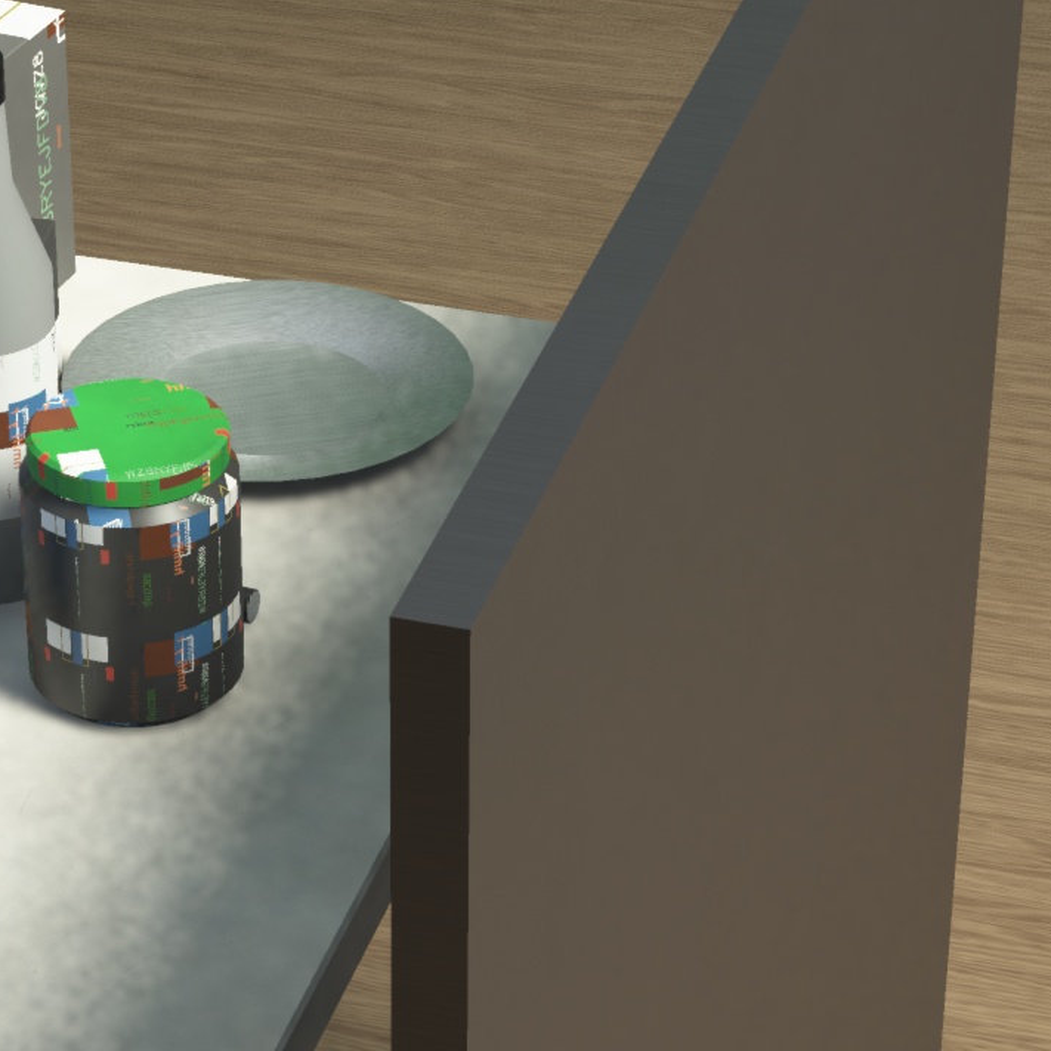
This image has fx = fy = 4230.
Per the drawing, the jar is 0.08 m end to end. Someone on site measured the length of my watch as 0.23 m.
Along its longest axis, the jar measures 0.08 m.
